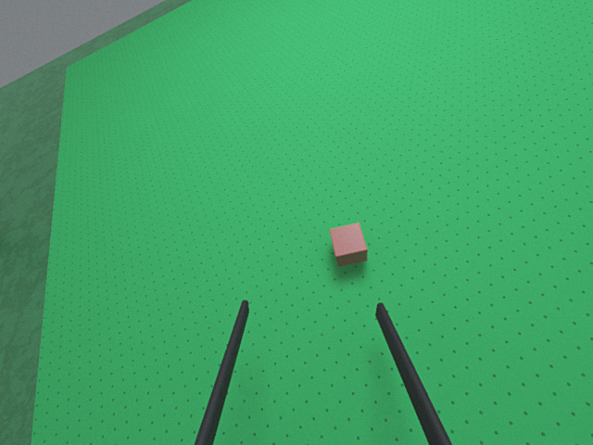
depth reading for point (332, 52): 33 cm
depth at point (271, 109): 31 cm
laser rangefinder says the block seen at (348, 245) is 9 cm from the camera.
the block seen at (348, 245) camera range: 9 cm
